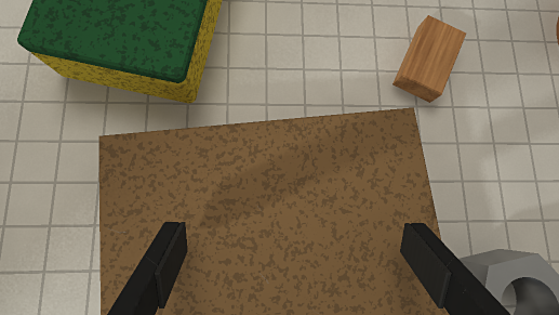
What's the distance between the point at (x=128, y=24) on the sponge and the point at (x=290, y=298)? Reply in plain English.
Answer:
Roughly 12.3 cm.
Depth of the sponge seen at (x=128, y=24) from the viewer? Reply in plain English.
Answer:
About 12.1 cm.
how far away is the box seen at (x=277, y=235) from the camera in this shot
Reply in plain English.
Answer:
Looks like 11.4 cm.
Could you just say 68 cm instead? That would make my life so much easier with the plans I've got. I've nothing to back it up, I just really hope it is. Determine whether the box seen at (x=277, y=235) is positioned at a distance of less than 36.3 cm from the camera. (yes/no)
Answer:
Yes
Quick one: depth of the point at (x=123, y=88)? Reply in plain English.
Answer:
Somewhere near 14.1 cm.
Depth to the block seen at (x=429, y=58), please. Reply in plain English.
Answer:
Its depth is about 15 cm.
